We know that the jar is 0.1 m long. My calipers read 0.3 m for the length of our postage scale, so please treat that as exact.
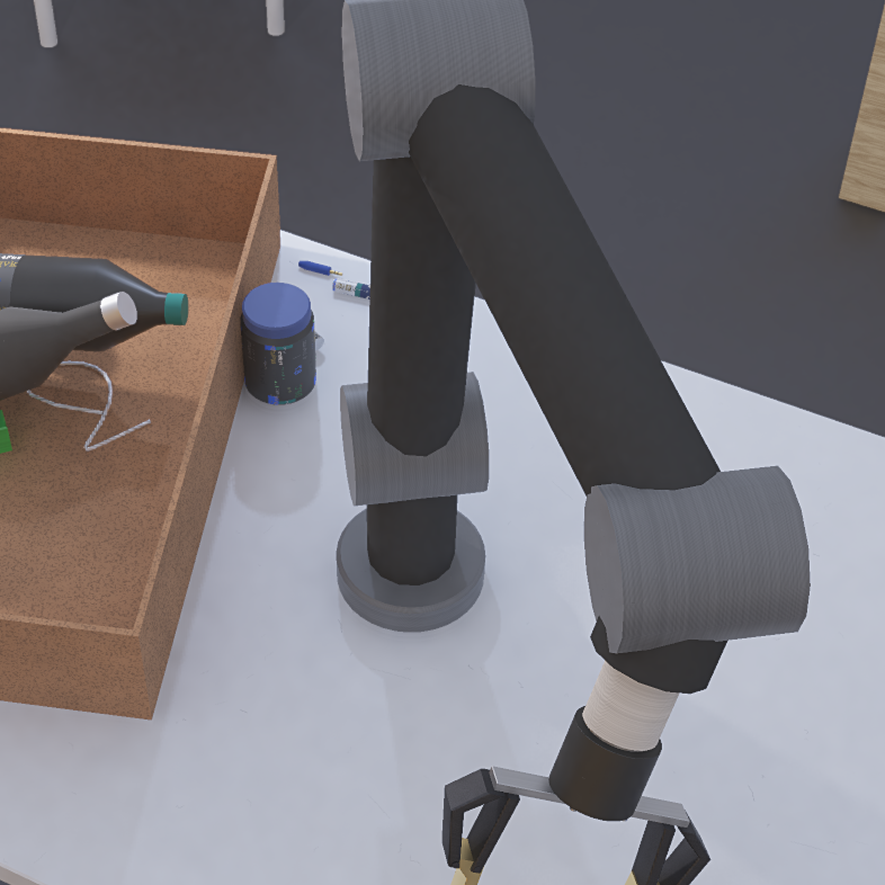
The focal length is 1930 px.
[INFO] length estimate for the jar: 0.1 m
